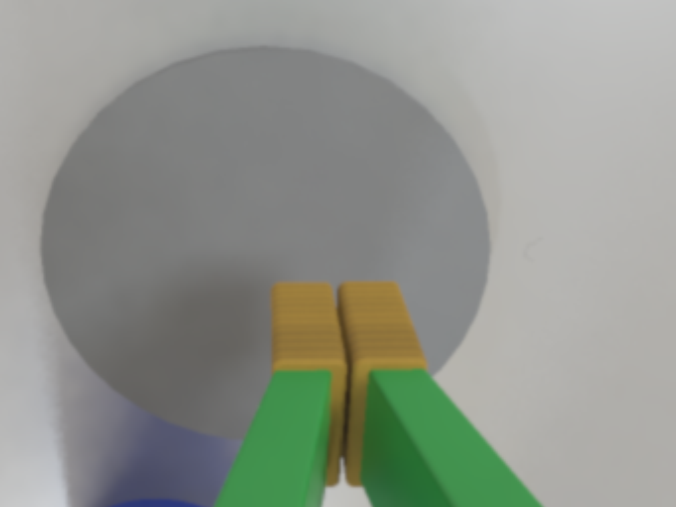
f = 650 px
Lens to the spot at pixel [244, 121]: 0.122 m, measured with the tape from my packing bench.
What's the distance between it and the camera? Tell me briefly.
No need to estimate: it's 0.122 m.

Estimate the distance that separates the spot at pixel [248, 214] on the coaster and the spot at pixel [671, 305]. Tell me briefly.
I get 0.097 m.

